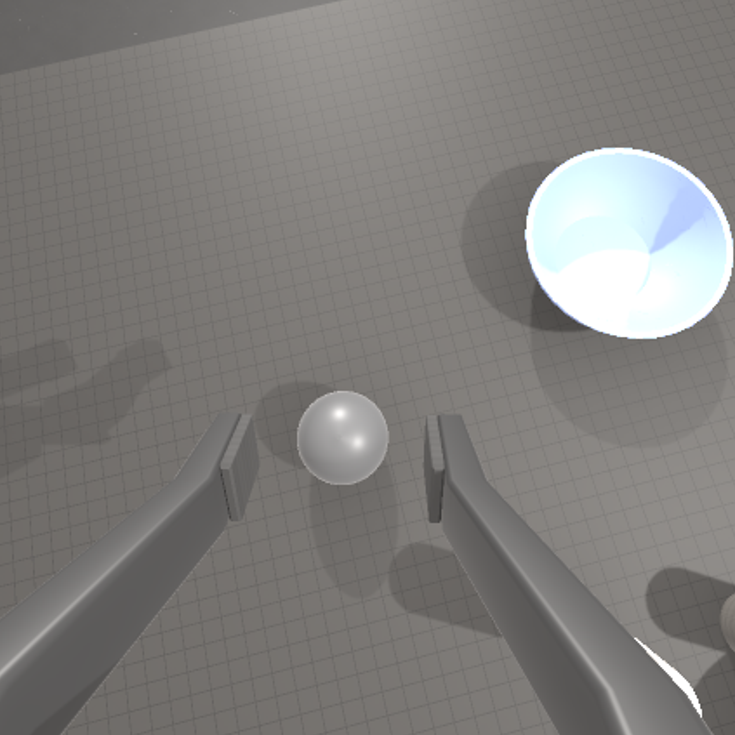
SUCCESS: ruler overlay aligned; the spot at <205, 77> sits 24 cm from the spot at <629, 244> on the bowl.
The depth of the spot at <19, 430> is 22.6 cm.
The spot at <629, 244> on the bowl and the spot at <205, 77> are 24 cm apart.
